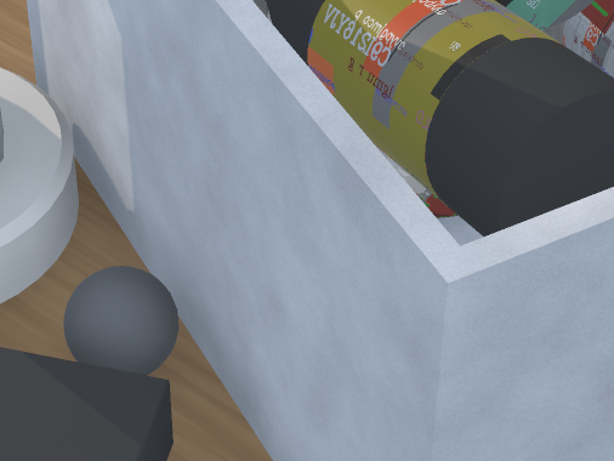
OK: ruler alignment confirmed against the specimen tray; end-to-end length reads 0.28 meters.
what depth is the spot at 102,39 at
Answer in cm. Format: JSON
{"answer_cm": 61.4}
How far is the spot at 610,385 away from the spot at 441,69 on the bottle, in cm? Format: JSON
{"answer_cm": 10.6}
